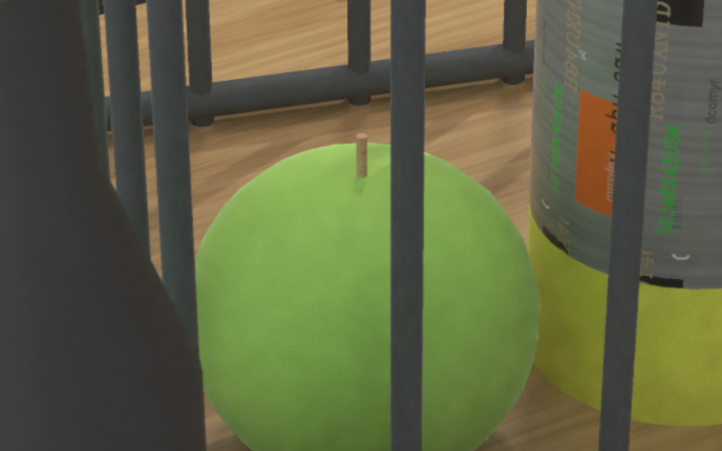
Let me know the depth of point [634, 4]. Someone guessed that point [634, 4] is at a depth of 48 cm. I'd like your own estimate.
about 51.6 cm
